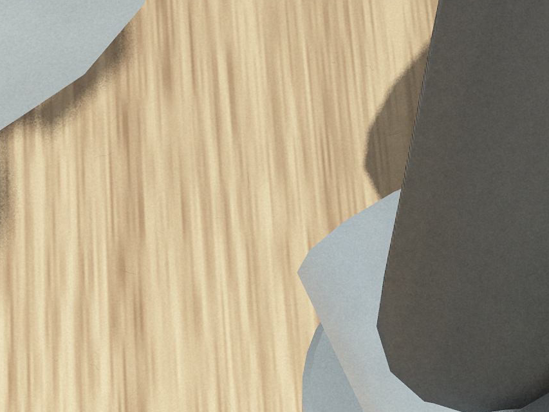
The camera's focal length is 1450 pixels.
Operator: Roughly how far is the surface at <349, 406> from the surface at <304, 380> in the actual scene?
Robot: It's about 1 inch.
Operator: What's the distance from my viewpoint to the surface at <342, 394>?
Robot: I'd estimate 28 inches.
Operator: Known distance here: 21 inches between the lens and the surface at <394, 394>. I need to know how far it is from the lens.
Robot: According to the information above, 21 inches.
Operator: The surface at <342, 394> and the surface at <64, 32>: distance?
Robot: 16.3 inches
